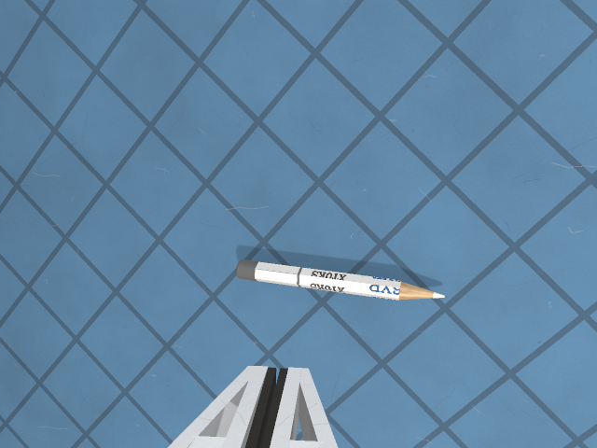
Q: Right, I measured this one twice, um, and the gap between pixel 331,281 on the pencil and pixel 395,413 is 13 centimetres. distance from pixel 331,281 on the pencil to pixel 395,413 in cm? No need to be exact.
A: 13 centimetres
